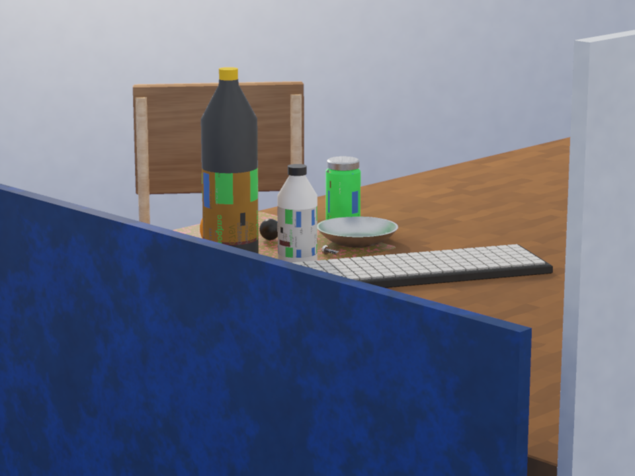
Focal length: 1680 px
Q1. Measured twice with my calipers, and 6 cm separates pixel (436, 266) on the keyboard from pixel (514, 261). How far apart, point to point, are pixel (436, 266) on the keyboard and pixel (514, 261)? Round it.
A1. 6 cm

